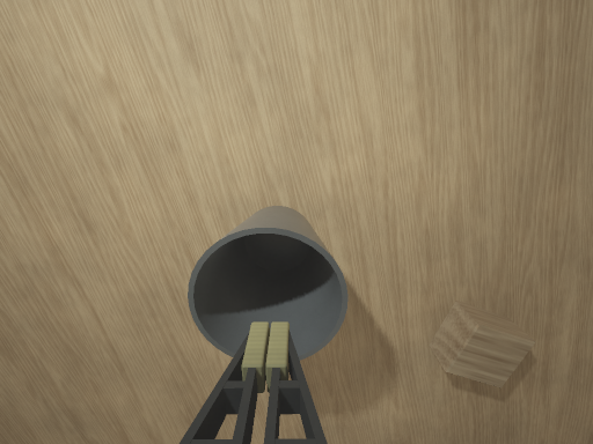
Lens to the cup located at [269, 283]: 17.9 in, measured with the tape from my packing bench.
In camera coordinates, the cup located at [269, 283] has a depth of 17.9 in.
